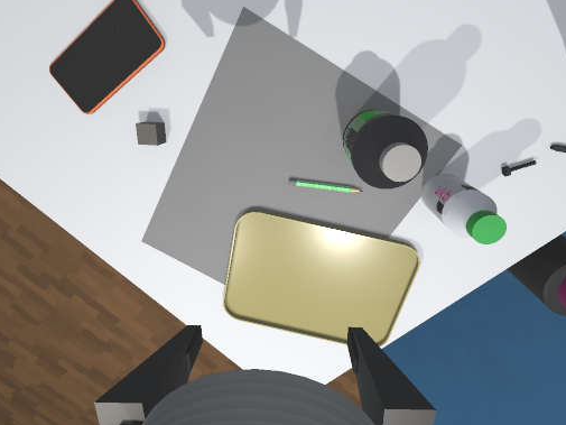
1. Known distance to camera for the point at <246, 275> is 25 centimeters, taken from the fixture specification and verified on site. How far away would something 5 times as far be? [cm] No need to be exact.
125 centimeters
